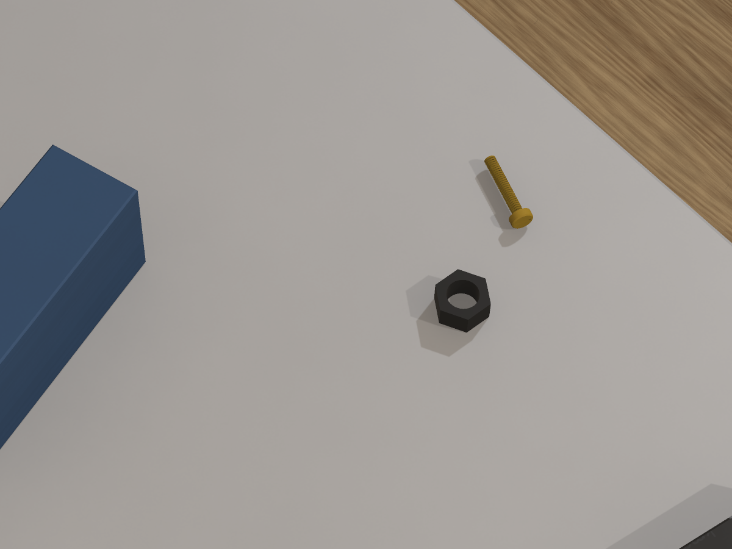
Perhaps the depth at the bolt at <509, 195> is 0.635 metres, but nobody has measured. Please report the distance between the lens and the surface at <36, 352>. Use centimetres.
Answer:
72.1
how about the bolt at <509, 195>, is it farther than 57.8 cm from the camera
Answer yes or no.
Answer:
Yes
